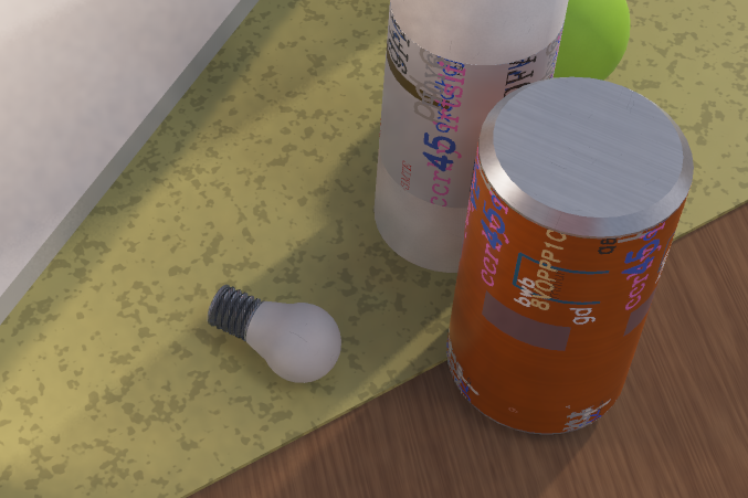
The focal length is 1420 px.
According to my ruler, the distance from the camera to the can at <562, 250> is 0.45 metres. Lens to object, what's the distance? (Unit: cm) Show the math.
Depth = 45.0 cm (your figure)
No estimate is needed, so the answer is 45.0 cm.
